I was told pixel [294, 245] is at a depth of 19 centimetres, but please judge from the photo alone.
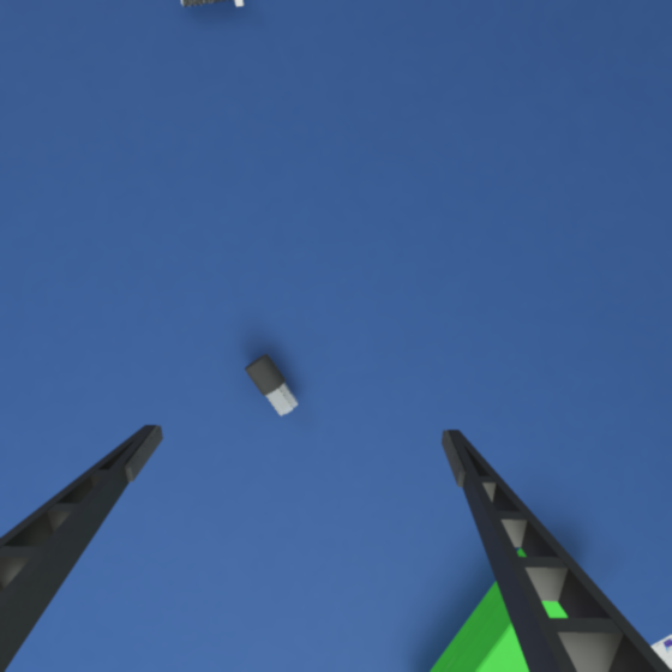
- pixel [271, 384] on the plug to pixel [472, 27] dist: 22 centimetres
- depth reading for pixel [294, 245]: 22 centimetres
